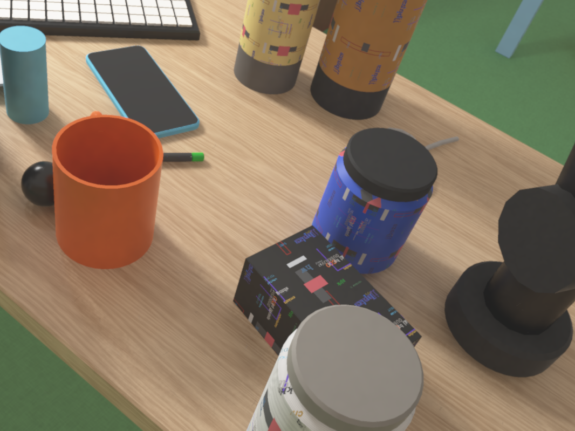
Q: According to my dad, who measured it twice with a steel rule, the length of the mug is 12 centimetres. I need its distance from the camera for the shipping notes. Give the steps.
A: Physical size ≈ 12.0 cm, as given
Edges: (93, 267), (112, 115)
Apparent size = √((112 - 93)² + (267 - 115)²) = 153 px
Focal length ≈ 640 px
Distance from the camera = focal length × physical size / apparent size = 640 × 12.0 / 153 = 50.2 cm
